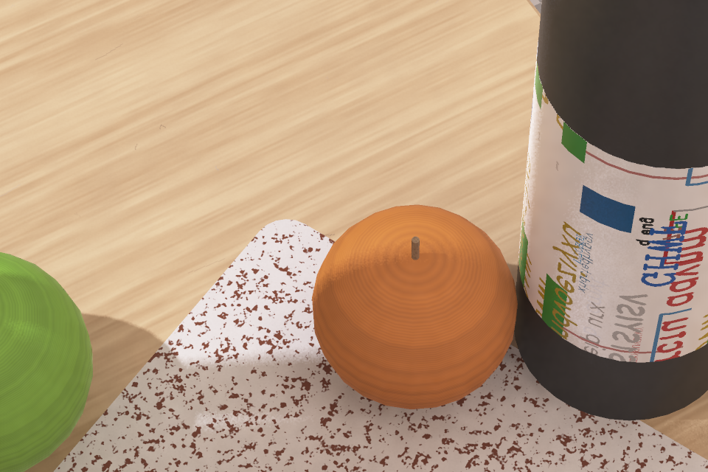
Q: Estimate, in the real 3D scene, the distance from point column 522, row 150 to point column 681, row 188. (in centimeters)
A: Close to 18.3cm.
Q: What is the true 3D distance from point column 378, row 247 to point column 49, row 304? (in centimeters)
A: Estimated: 10.7cm.
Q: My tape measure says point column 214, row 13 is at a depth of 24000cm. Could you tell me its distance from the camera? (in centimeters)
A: 24000cm can't be right. It looks like about 83.3cm.
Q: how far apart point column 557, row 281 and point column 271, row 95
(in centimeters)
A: They're about 17.2cm apart.
